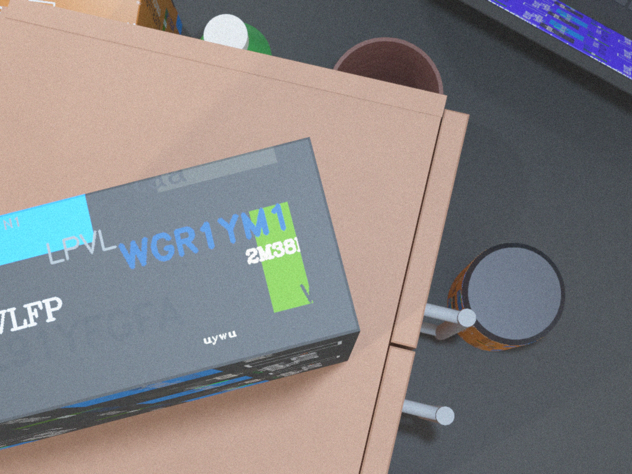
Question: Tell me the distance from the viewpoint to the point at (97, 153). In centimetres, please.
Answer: approx. 59.8 cm

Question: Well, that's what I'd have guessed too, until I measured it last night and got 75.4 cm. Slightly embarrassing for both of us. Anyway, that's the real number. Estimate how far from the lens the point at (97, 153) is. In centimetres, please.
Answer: 75.4 cm

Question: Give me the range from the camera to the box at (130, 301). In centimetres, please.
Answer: approx. 38.4 cm

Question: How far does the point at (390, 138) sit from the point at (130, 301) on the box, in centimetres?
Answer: approx. 39.7 cm

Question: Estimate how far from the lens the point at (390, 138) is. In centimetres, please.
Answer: approx. 75.2 cm

